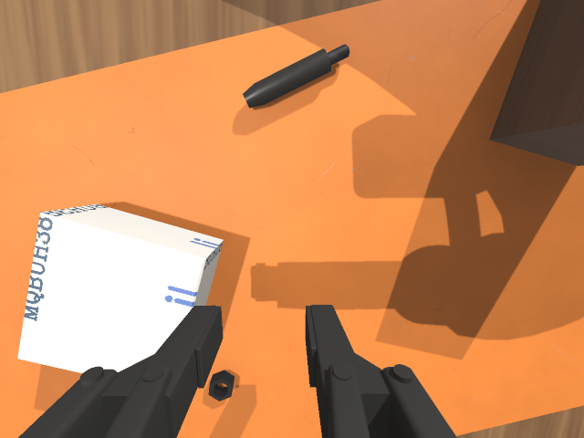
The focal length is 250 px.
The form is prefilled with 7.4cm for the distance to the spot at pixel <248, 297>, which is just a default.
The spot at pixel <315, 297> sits 14.2cm from the camera.
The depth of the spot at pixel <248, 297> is 14cm.
